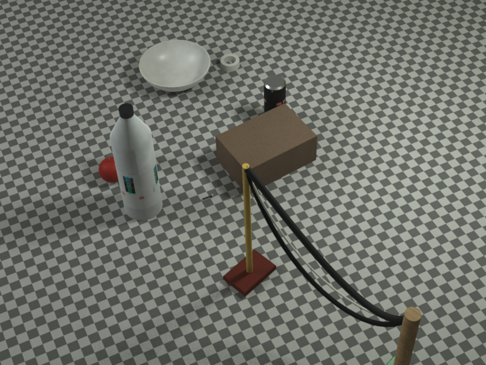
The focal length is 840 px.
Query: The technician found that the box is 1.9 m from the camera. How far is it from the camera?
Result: 1.9 m
